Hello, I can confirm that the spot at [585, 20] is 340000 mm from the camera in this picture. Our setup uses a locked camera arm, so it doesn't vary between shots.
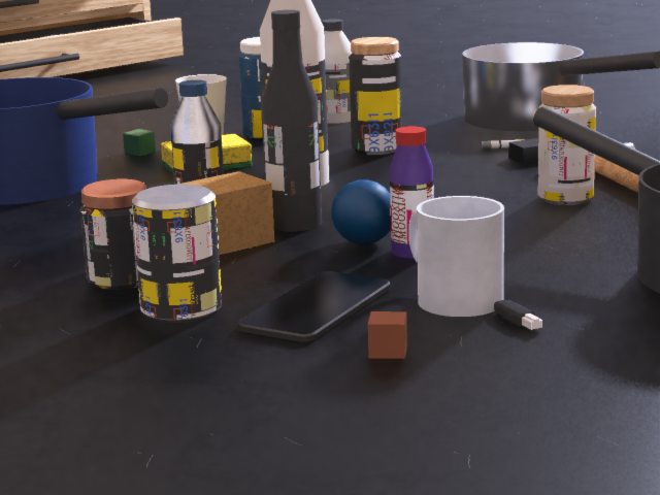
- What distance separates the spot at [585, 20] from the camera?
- About 2842 mm, going by the photo. Is 340000 mm a typo?
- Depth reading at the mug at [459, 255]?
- 1199 mm
